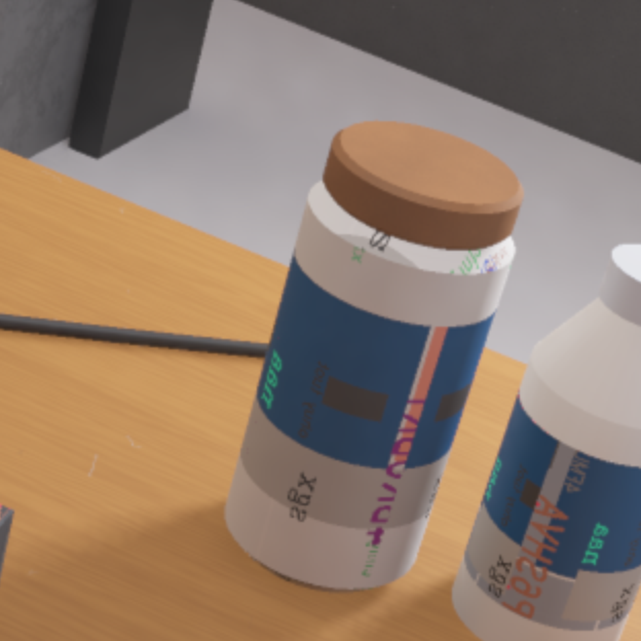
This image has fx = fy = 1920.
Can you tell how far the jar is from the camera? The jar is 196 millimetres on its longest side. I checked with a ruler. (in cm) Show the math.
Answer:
Real size ≈ 19.6 cm (as stated)
Edges: (307, 586), (437, 131)
Size in the image = sqrt((437 - 307)^2 + (586 - 131)^2) = 473 px
Distance from the camera = focal length * real size / size in the image = 1920 * 19.6 / 473 = 79.6 cm
